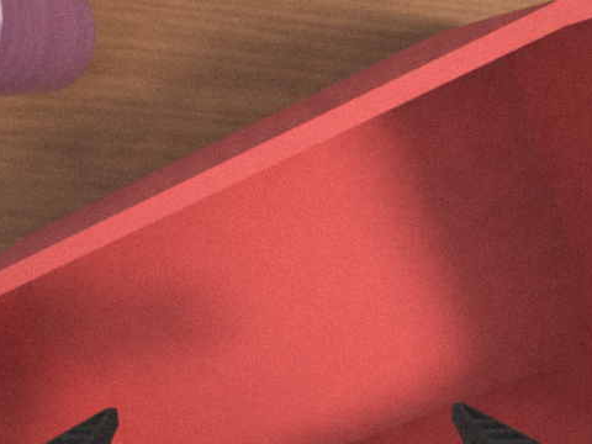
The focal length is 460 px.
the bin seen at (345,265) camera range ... 22.1 centimeters
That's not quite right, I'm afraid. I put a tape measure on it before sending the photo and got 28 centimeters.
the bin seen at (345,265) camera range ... 28 centimeters
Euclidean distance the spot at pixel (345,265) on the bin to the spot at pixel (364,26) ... 13.5 centimeters
